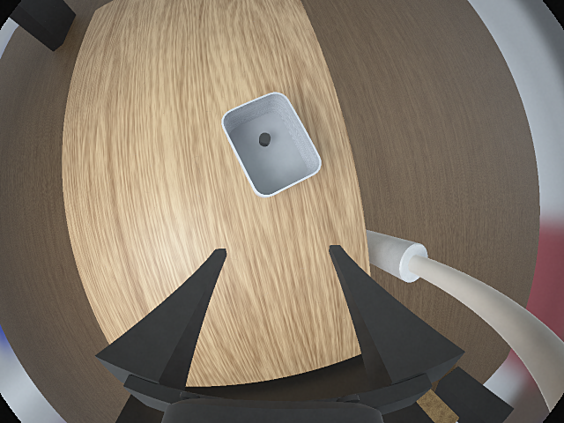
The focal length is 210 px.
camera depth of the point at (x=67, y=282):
834 mm.
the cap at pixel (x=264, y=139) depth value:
326 mm.
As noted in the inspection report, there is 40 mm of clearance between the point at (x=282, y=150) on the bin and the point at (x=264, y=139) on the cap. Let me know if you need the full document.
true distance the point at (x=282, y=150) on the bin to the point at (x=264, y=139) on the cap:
40 mm.
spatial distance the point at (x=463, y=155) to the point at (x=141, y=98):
1889 mm.
